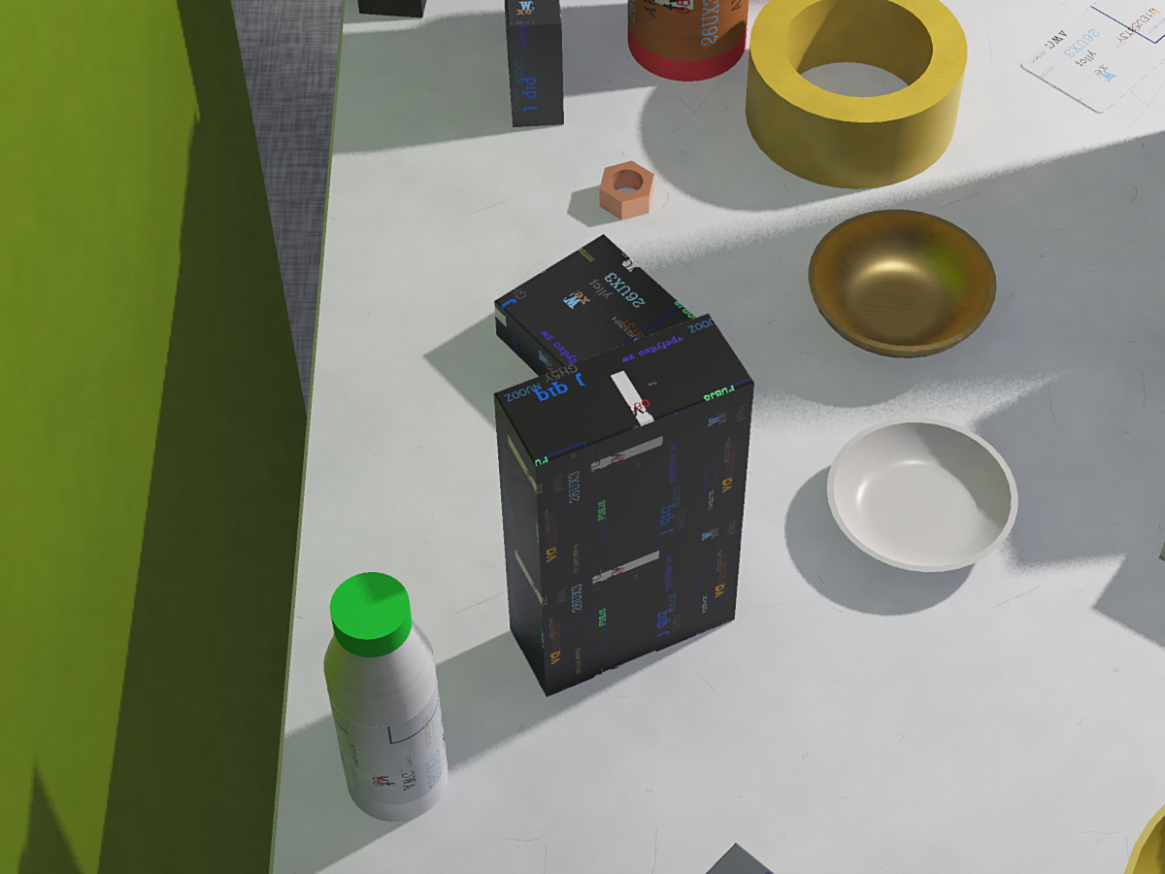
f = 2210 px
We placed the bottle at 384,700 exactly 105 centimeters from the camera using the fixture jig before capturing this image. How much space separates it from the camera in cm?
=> 105
